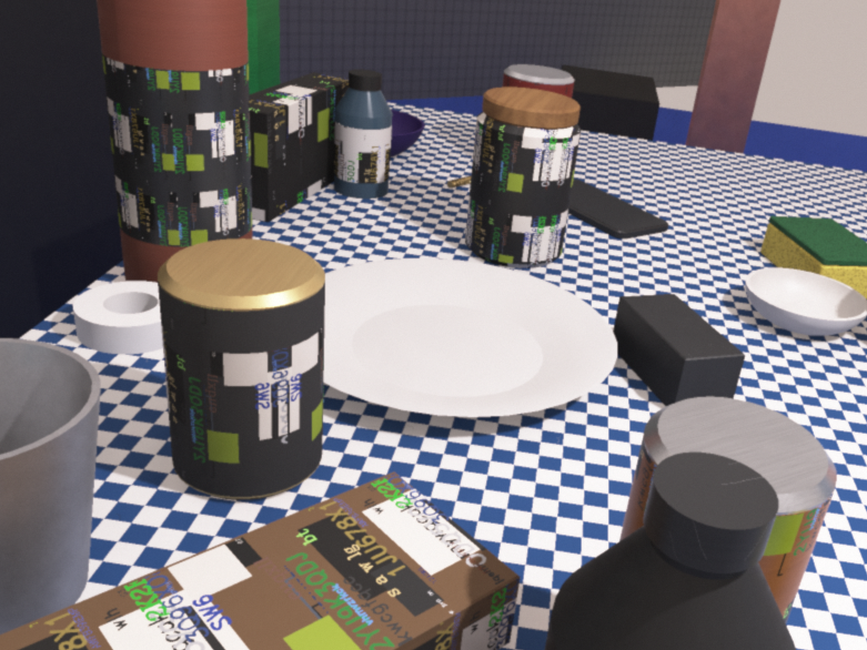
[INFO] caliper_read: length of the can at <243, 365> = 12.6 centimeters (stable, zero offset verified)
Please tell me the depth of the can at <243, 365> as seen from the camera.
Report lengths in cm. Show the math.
Actual size = 12.6 cm (as stated)
Edge pixels: (241, 239), (241, 499)
Size in the image = 499 - 239 = 260 px
Focal length ≈ 870 px
Depth = focal length · actual size / size in the image = 870 · 12.6 / 260 = 42.2 cm
